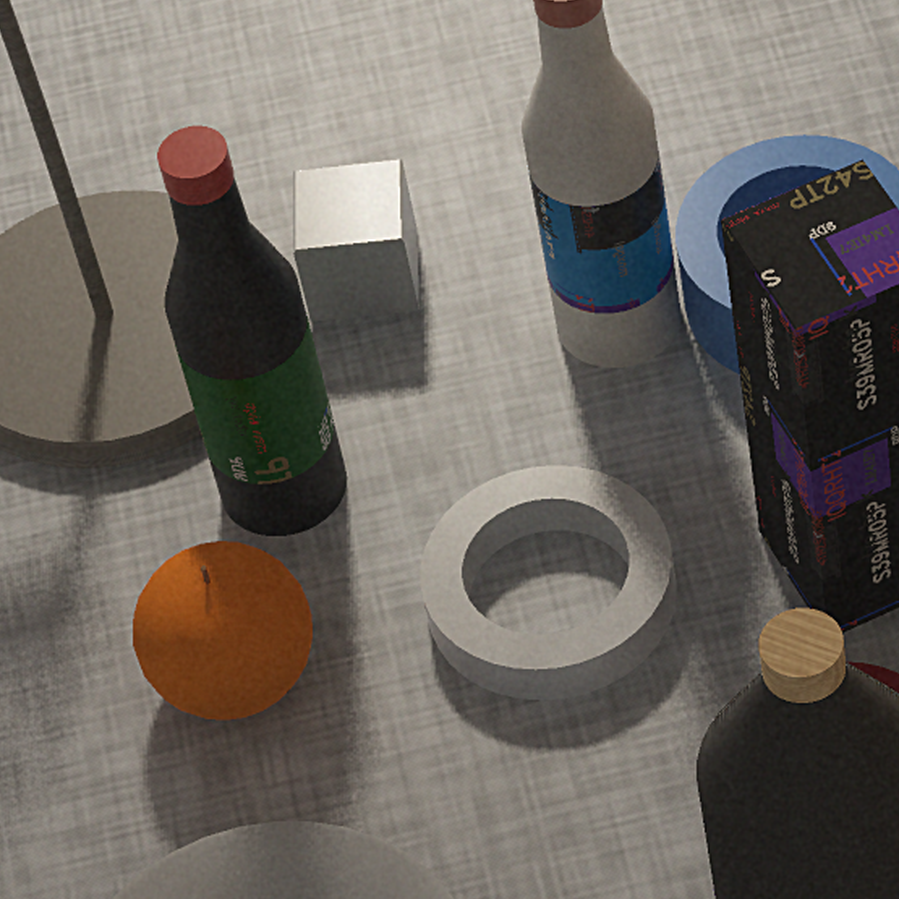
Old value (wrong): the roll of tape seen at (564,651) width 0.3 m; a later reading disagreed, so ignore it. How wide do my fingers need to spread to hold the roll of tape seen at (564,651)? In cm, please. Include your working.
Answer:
Distance from the camera: about 182.4 cm
Edge pixels: (426, 613), (672, 552)
Size in pixels = sqrt((672 - 426)^2 + (613 - 552)^2) = 253 px
Focal length: about 4070 px
Actual size = distance from the camera * size in pixels / focal length = 182.4 * 253 / 4070 = 11.3 cm
